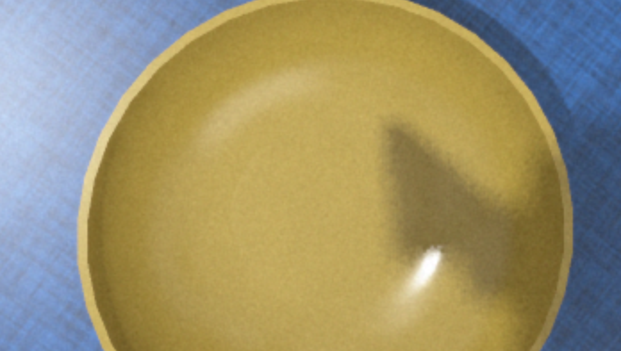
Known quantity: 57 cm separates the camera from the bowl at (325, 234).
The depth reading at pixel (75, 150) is 56 cm.
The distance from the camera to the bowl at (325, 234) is 57 cm.
